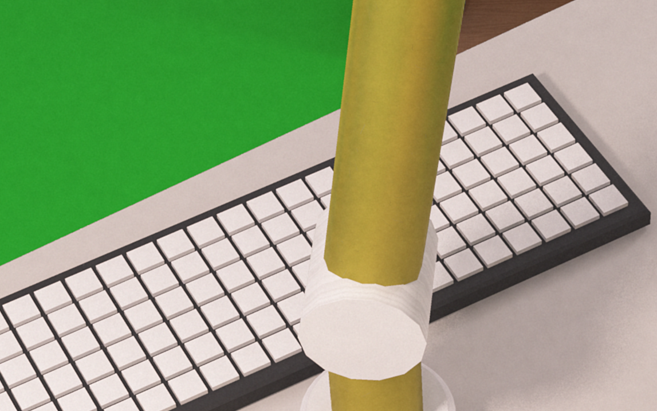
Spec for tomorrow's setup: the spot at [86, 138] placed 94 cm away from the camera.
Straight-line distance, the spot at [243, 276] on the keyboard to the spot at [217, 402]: 8.6 cm.
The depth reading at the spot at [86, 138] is 256.1 cm.
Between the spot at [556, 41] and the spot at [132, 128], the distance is 109.4 cm.
